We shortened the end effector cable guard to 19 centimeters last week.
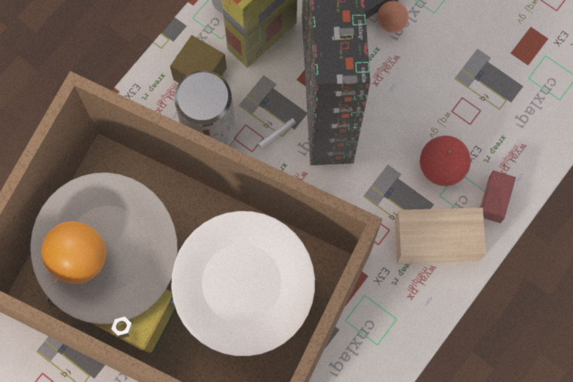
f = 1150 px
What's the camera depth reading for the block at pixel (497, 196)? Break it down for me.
Physical span ~ 5.8 cm
Edge pixels: (490, 219), (503, 173)
Span in the image = sqrt((503 - 490)**2 + (219 - 173)**2) = 48 px
Depth = focal length * physical span / span in the image = 1150 * 5.8 / 48 = 139.0 cm
